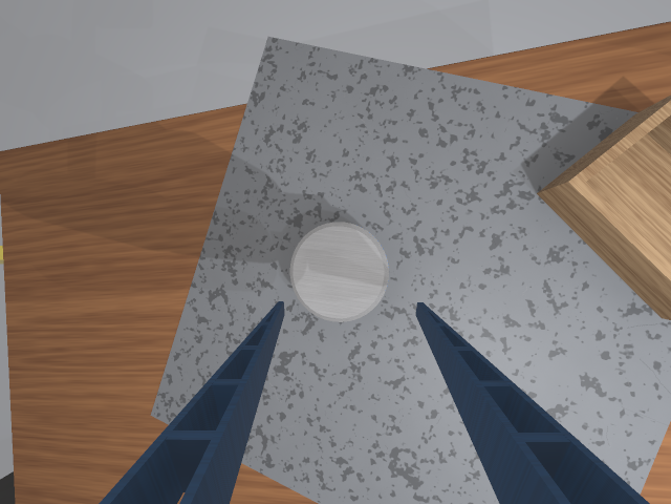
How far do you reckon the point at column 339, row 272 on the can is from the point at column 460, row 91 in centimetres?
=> Looks like 19.7 cm.
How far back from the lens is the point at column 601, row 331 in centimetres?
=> I'd say 20.2 cm.
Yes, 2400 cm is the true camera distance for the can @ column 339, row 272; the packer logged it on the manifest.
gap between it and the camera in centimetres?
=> That 2400 cm doesn't fit this picture. I'd estimate 20.3 cm.
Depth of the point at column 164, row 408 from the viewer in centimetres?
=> That's 26.9 cm.
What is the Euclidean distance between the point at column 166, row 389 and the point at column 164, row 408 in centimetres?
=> About 2.2 cm, straight-line.
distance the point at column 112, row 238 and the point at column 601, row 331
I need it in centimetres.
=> Approximately 49.2 cm.
